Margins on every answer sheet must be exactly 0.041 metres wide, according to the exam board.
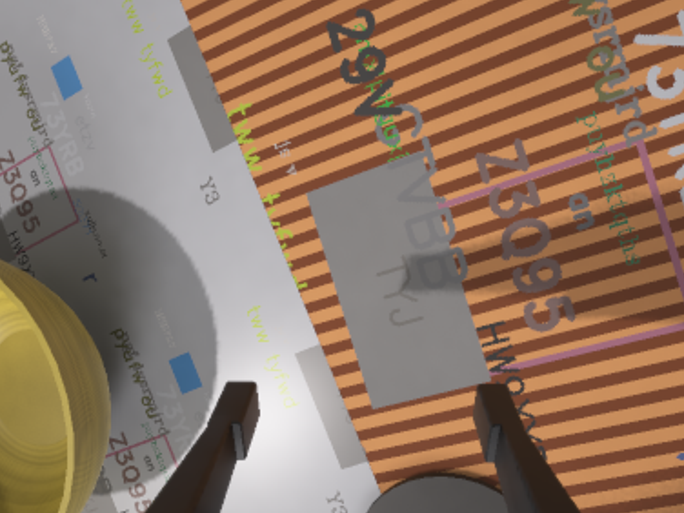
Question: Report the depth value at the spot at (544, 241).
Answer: approx. 0.181 metres

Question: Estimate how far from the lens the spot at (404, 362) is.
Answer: approx. 0.198 metres

